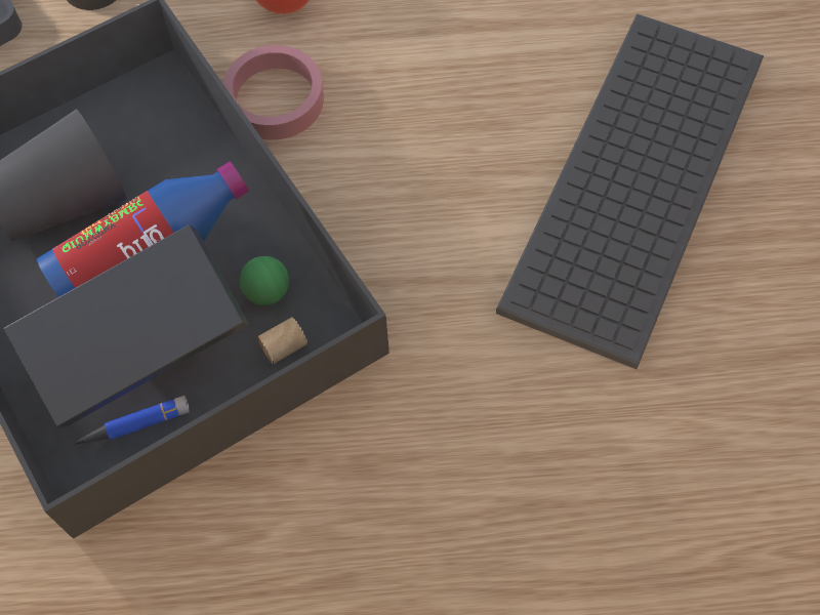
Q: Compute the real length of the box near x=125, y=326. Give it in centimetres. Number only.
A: 16.8
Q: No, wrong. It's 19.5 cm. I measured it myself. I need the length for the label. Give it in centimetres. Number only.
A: 19.5
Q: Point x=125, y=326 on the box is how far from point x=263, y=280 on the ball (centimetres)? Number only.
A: 15.5
